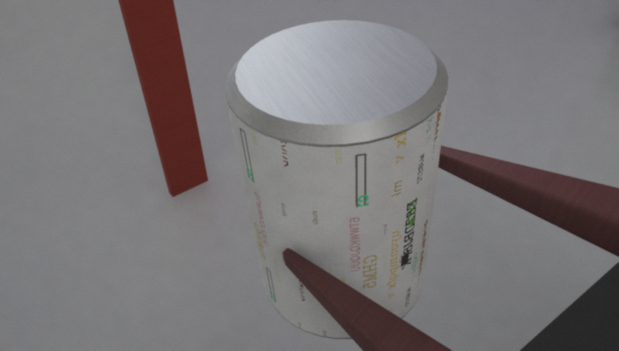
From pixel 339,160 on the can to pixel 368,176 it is 1 cm.
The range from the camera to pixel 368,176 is 16 cm.
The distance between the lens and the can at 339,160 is 15 cm.
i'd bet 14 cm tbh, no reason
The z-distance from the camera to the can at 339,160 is 15 cm.
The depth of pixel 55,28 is 323 cm.
